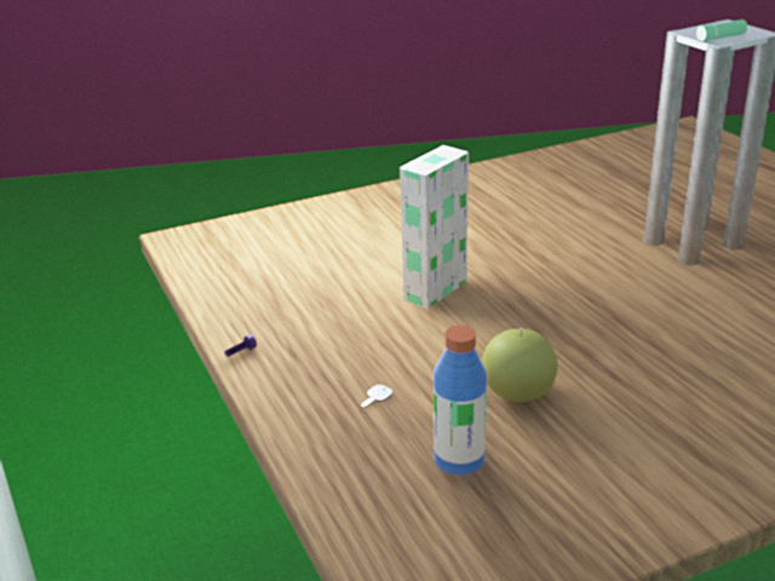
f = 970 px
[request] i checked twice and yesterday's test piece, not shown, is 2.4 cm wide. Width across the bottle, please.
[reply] The true width of the bottle is 5.1 cm.
